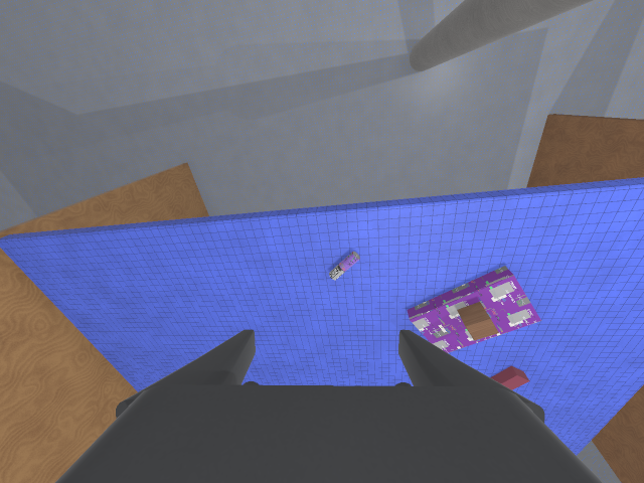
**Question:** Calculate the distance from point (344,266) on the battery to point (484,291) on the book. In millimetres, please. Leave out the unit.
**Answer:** 243

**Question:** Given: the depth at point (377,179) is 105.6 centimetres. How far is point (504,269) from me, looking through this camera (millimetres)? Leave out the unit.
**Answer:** 402

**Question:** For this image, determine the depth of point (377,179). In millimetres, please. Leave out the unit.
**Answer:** 1056

